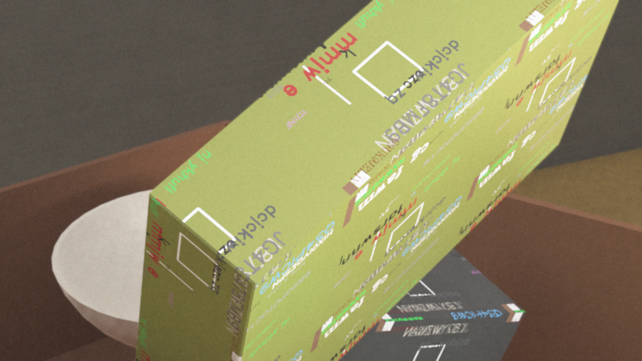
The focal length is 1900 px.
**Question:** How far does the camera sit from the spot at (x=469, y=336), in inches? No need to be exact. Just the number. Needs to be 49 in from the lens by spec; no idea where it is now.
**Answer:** 40

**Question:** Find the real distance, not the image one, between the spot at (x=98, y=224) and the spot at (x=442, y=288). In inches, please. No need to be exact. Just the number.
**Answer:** 9

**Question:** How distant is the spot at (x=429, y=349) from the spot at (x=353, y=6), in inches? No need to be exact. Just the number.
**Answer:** 104

